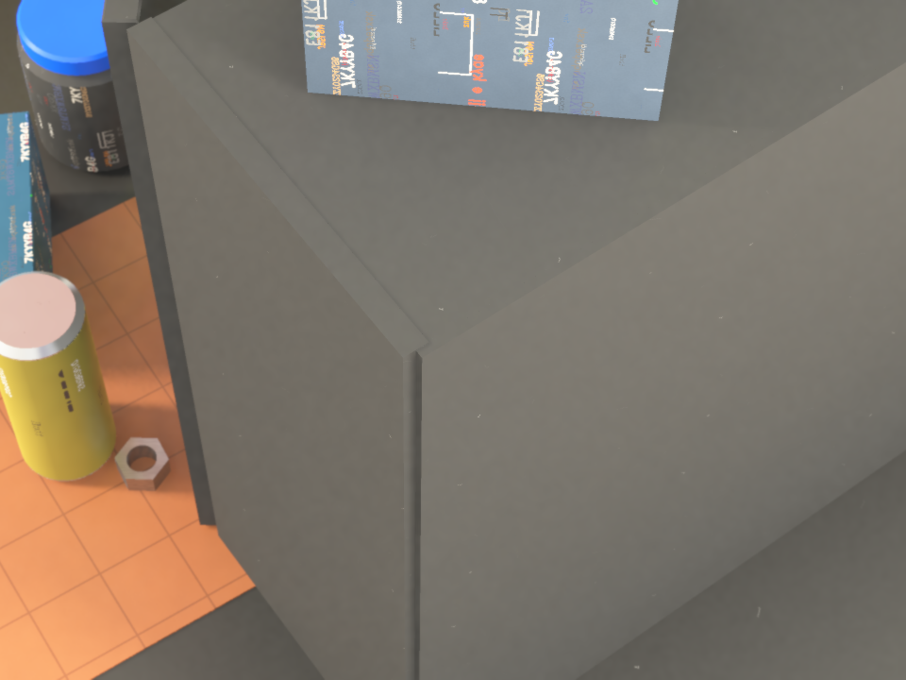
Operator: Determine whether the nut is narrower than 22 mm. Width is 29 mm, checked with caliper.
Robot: Nope
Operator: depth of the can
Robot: 1006 mm
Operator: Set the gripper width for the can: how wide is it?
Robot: 51 mm
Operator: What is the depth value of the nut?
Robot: 1105 mm
